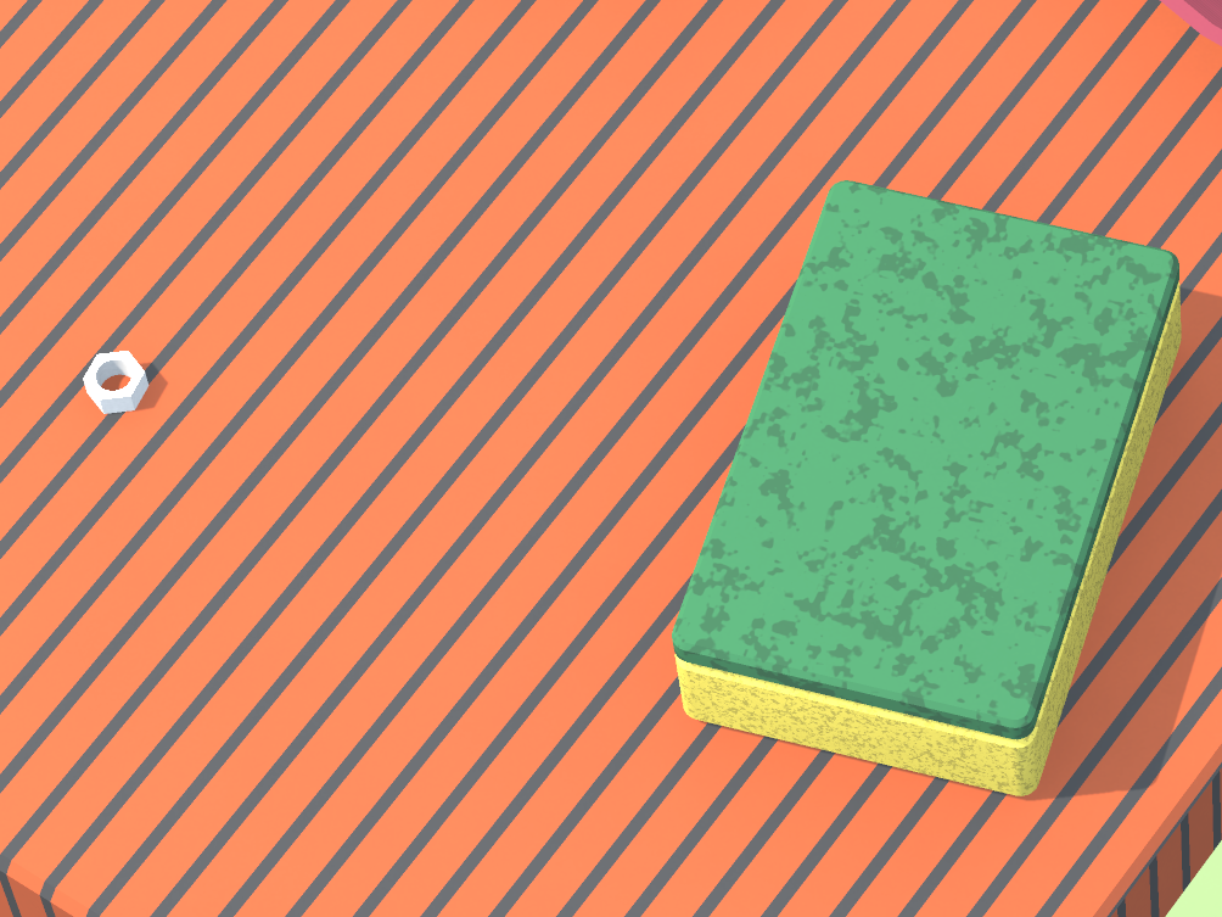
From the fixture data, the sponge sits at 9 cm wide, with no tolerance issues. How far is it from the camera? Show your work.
Actual size ~ 9.0 cm, as given
Edges: (746, 425), (1116, 544)
Size in the image = sqrt((1116 - 746)**2 + (544 - 425)**2) = 389 px
Focal length ~ 6680 px
Depth = focal length * actual size / size in the image = 6680 * 9.0 / 389 = 154.6 cm
